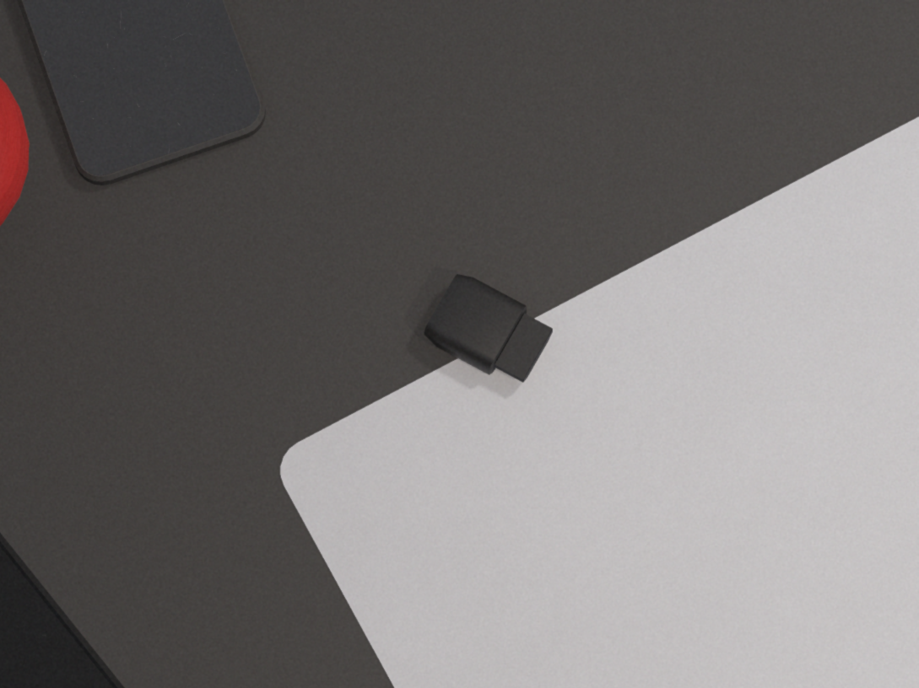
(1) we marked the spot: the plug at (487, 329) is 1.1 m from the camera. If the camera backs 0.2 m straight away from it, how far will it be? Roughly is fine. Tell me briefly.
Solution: That comes to 1.3 m.
